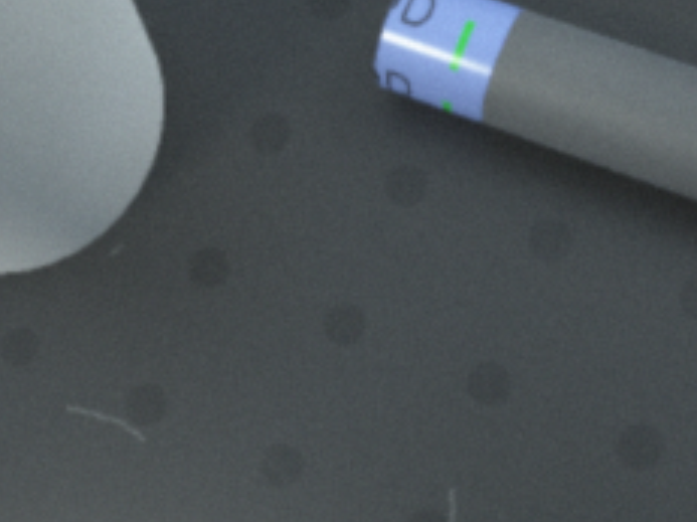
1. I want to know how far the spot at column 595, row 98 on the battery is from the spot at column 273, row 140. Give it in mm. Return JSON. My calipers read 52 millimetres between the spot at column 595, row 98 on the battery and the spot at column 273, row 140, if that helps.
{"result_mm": 52}
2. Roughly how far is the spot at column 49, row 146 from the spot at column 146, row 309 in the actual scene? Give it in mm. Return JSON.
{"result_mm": 41}
